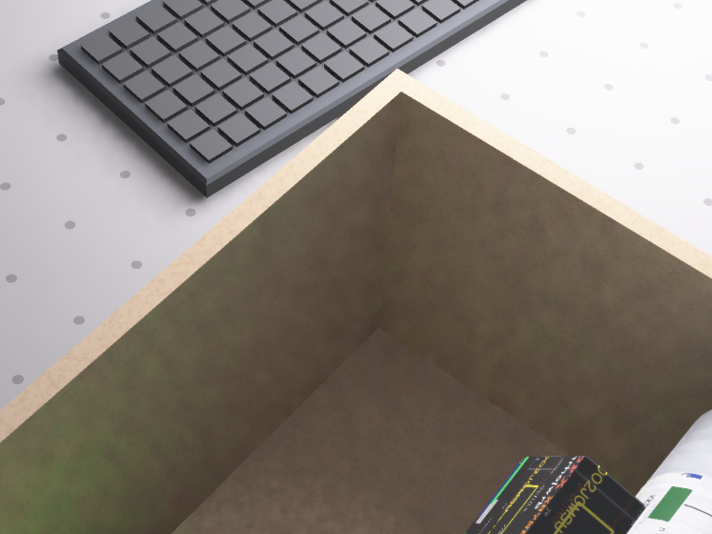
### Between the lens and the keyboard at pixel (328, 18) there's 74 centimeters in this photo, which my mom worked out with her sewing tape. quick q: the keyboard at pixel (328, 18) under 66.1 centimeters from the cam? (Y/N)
N

